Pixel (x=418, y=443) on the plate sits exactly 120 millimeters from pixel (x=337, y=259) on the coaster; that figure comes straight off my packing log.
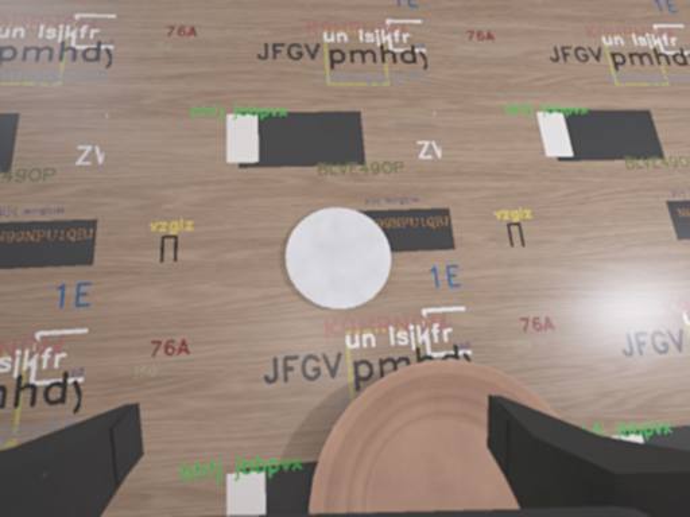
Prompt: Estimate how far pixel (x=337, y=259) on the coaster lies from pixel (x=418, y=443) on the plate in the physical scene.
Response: 120 millimeters

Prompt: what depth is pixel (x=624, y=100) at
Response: roughly 340 millimeters

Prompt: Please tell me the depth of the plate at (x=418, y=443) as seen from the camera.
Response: roughly 251 millimeters

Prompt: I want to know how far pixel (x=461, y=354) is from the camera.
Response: roughly 271 millimeters

